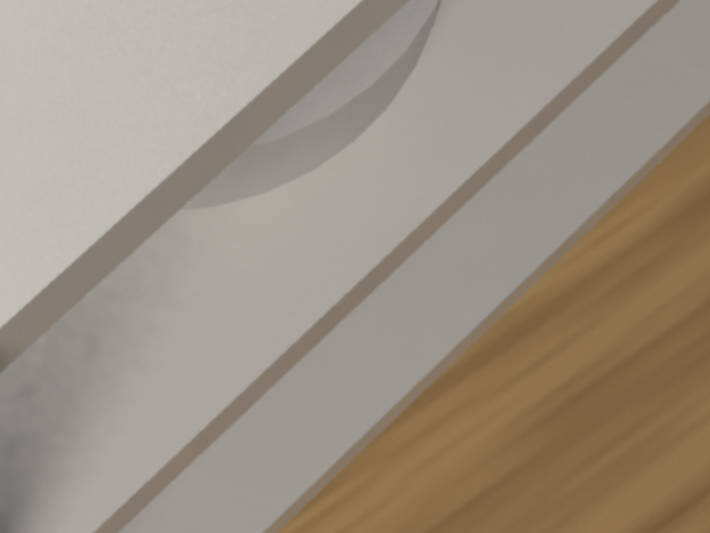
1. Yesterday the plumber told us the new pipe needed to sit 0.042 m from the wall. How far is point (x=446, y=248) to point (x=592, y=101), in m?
Approx. 0.049 m
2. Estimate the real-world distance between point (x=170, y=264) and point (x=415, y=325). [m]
Approx. 0.164 m
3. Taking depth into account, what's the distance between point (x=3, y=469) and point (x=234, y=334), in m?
Approx. 0.045 m
